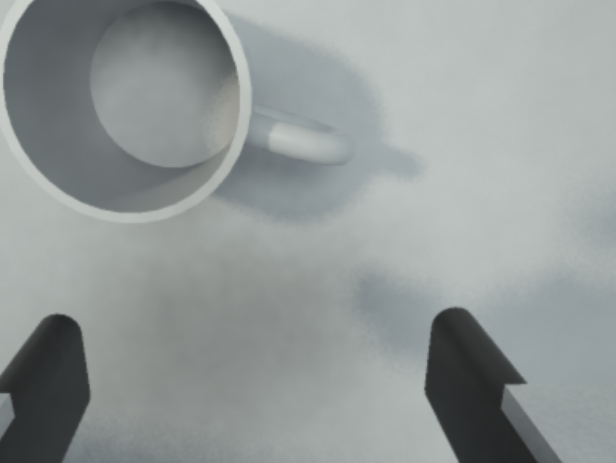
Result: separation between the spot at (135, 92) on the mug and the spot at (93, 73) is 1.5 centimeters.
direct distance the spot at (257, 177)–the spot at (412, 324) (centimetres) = 8.4
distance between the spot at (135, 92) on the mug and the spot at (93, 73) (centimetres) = 1.5
